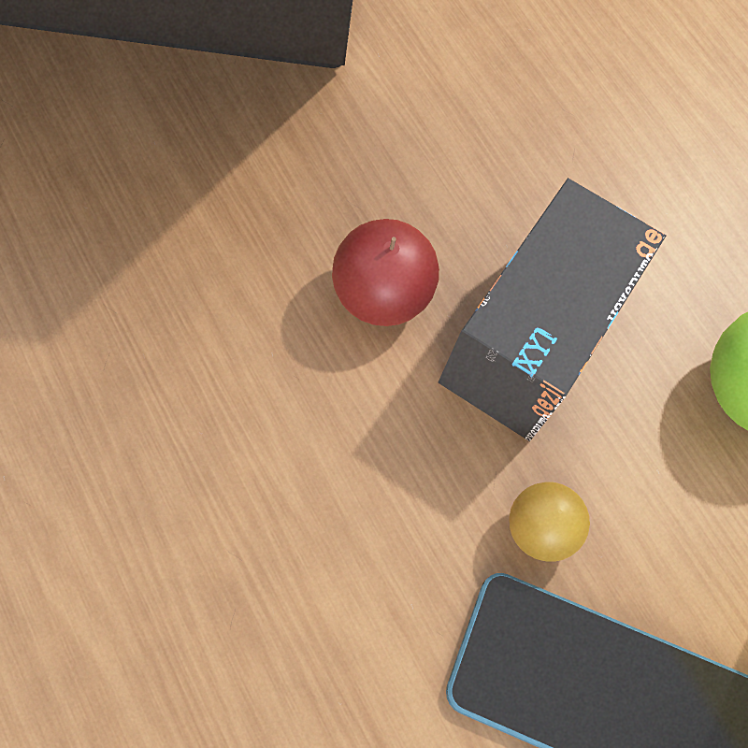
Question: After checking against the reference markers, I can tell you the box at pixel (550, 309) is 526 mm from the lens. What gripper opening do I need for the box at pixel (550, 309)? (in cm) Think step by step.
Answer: Depth: about 52.6 cm, as given
Edge pixels: (499, 276), (601, 340)
Size in pixels = sqrt((601 - 499)^2 + (340 - 276)^2) = 120 px
Focal length: about 990 px
True size = depth * size in pixels / focal length = 52.6 * 120 / 990 = 6.4 cm
